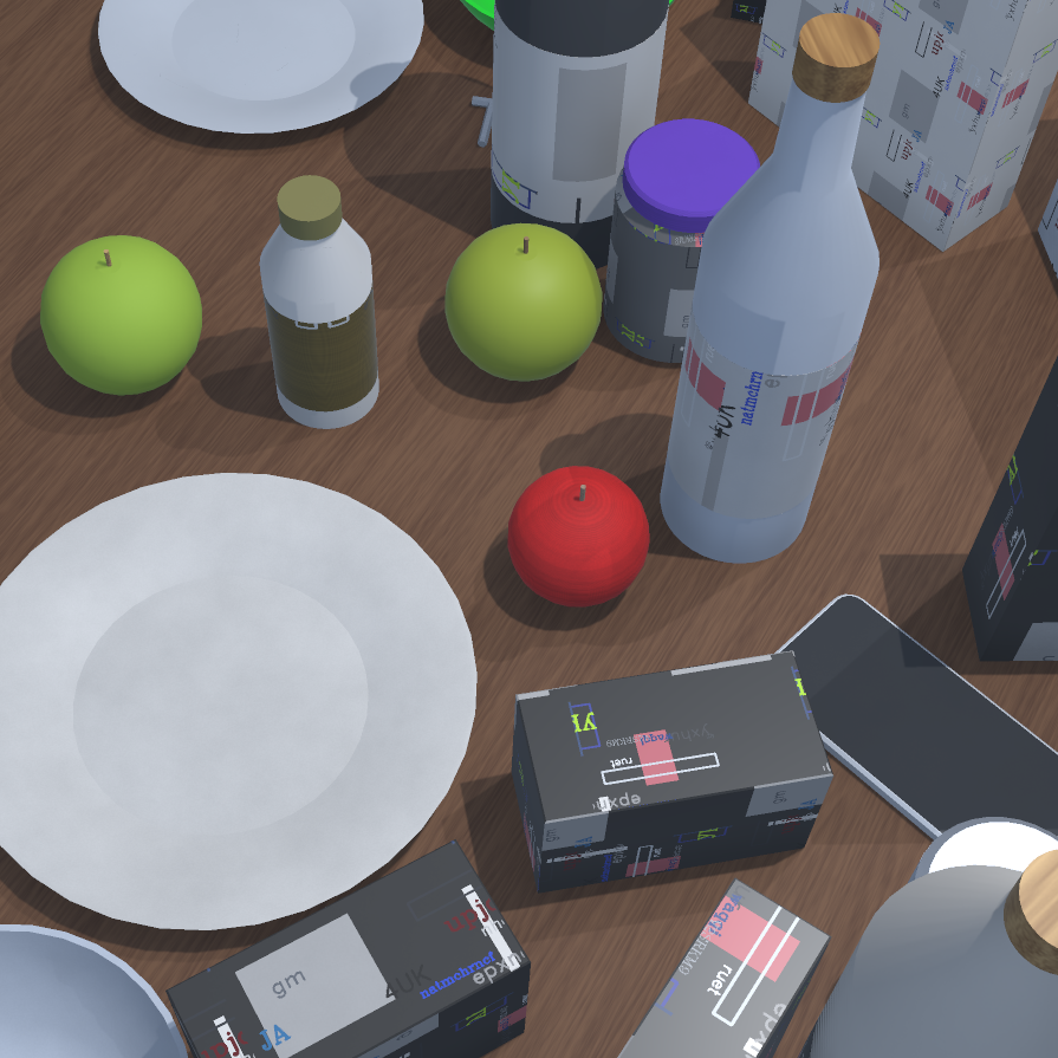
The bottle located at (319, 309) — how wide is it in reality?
I'd put it at 5.3 centimeters.
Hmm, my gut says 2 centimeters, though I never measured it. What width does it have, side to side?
5.3 centimeters wide.
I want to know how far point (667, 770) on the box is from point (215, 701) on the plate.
Close to 23 centimeters.
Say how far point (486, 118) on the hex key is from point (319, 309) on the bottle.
About 26 centimeters apart.
